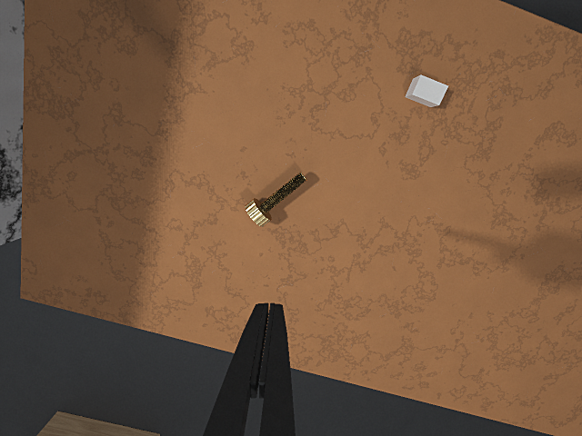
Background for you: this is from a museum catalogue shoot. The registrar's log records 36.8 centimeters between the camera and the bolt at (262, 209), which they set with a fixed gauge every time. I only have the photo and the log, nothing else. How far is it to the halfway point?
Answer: 18.4 centimeters
